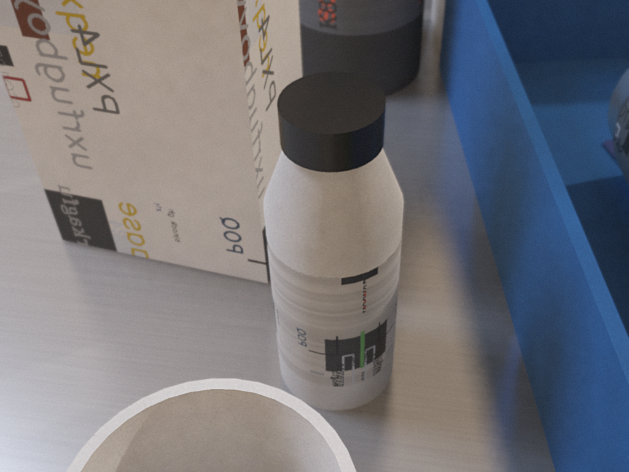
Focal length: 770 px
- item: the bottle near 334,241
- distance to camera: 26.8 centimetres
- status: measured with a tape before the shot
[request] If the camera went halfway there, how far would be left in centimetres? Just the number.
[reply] 13.4
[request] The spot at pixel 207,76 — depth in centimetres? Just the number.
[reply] 31.4
